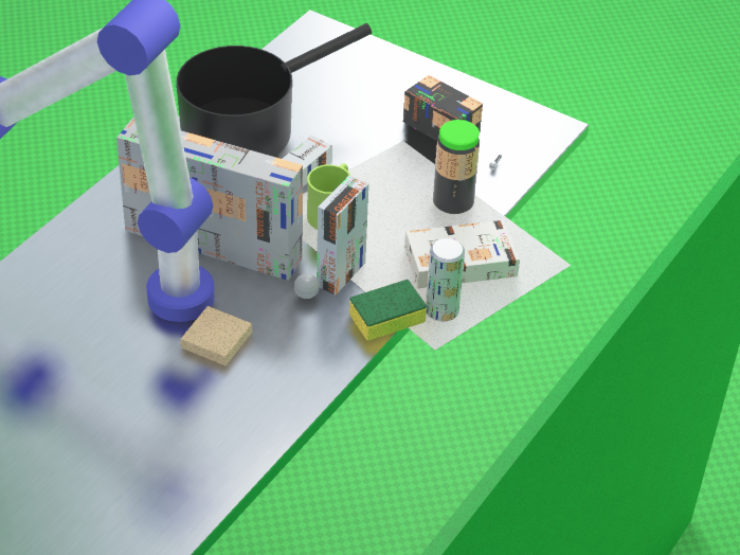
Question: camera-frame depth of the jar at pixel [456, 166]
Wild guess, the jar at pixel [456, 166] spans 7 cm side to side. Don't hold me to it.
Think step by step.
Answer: Real size ~ 6.7 cm
Opposite edges: (436, 164), (477, 169)
Size in pixels = sqrt((477 - 436)**2 + (169 - 164)**2) = 41 px
Focal length ~ 1610 px
Distance from the camera = focal length * real size / size in pixels = 1610 * 6.7 / 41 = 263.1 cm
